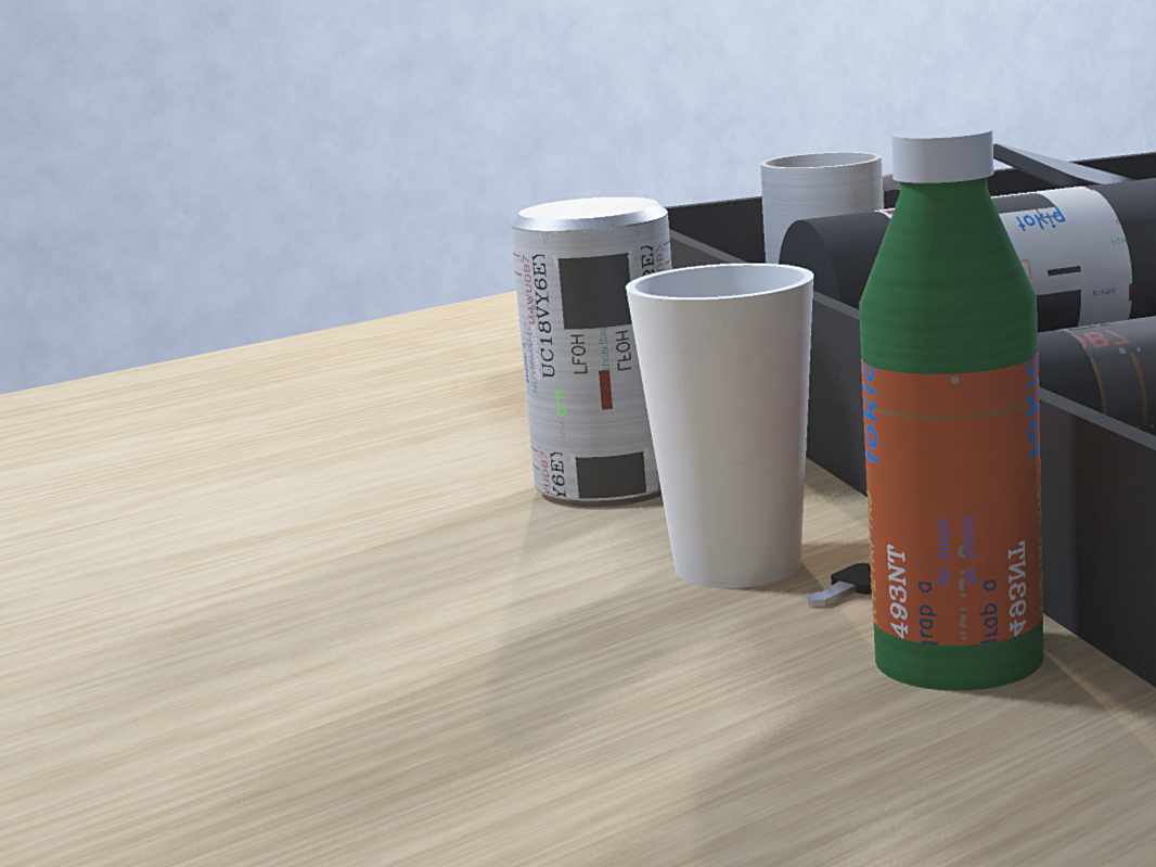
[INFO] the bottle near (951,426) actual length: 171 mm
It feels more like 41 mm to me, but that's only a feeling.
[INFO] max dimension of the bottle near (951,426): 171 mm
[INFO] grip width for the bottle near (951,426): 52 mm
